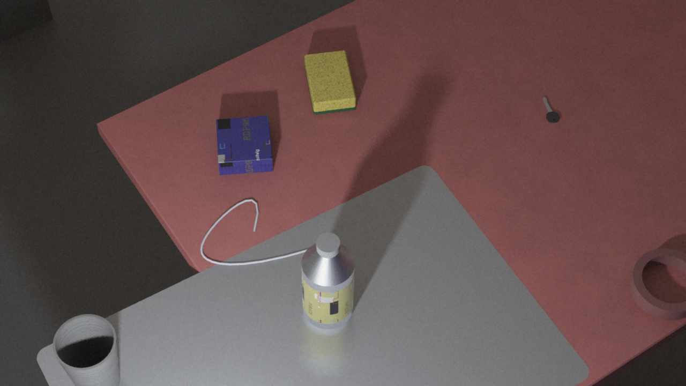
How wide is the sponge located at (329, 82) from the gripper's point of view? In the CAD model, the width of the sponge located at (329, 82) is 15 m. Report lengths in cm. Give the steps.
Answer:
15 m can't be right, so I'll go by the picture.
Depth ≈ 181.7 cm
Edge pixels: (308, 86), (351, 78)
Span in pixels = √((351 - 308)² + (86 - 78)²) = 44 px
Focal length ≈ 1190 px
True span = depth × span in pixels / focal length = 181.7 × 44 / 1190 = 6.7 cm
